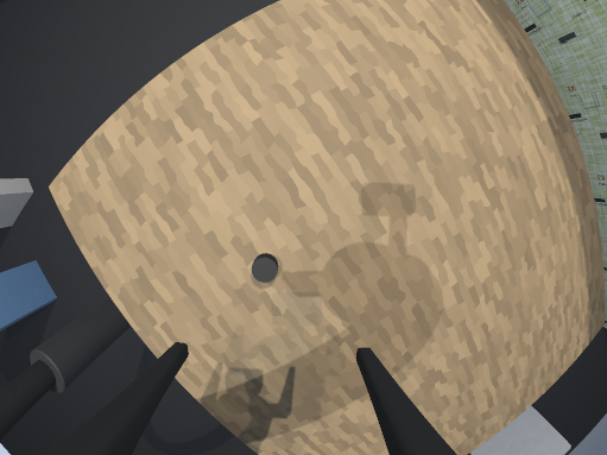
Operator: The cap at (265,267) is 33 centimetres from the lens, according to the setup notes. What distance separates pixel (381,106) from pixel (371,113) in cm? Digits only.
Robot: 1.9
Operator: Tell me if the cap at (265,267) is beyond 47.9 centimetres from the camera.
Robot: no
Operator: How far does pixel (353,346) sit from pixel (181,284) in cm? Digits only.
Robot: 25.7
